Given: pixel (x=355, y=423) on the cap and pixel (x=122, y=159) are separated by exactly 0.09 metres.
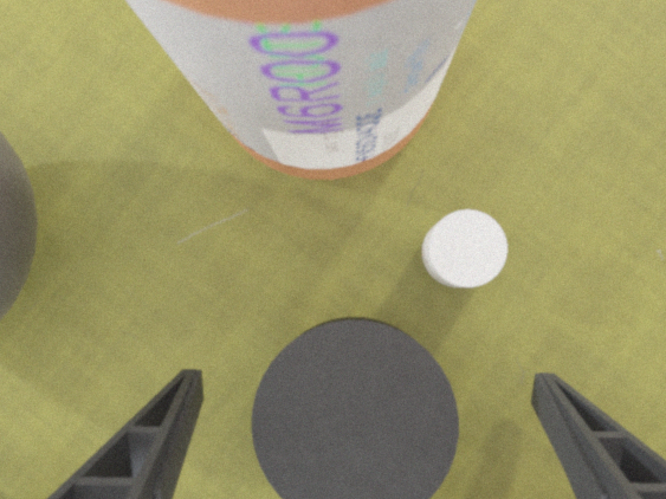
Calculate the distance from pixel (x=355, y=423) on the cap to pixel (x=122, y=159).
0.09 metres
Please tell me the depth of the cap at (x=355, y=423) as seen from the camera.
0.14 metres
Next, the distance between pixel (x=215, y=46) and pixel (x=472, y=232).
0.08 metres
